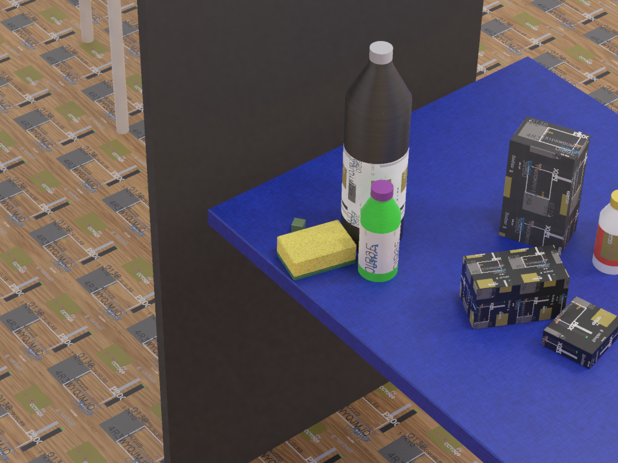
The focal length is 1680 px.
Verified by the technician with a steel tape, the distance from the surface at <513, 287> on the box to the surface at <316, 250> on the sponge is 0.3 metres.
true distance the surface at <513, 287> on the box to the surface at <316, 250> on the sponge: 0.3 metres.
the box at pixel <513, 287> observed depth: 2.4 metres.
